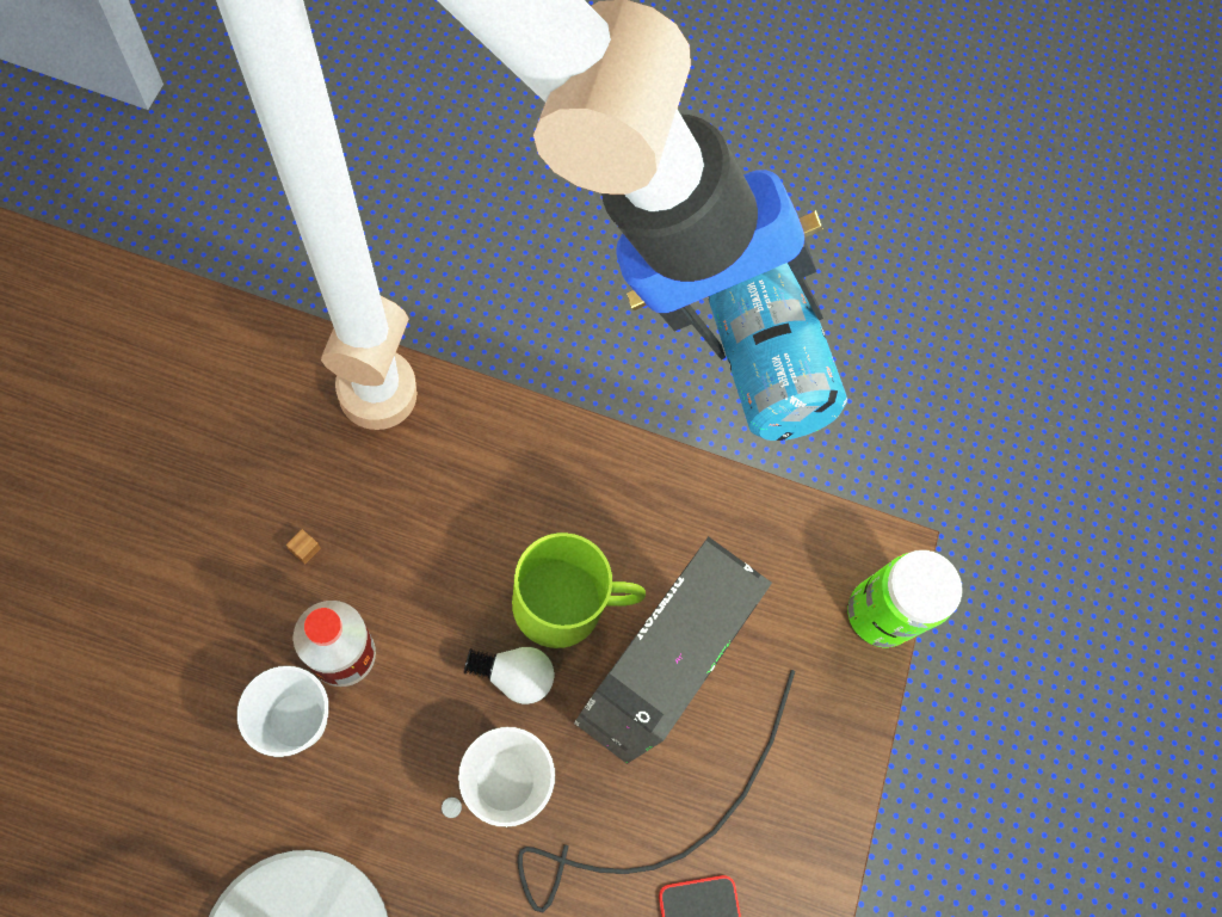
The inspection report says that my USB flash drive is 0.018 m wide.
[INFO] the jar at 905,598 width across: 0.068 m
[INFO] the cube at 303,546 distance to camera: 1.042 m
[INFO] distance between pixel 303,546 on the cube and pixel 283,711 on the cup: 0.155 m
